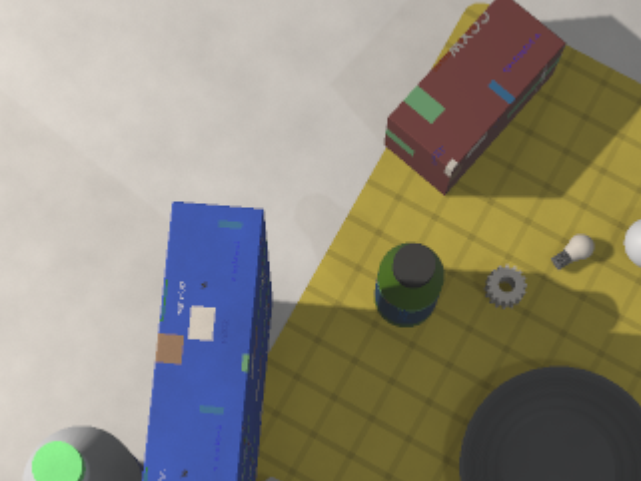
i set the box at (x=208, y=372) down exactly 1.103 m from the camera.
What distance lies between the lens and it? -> 1.103 m
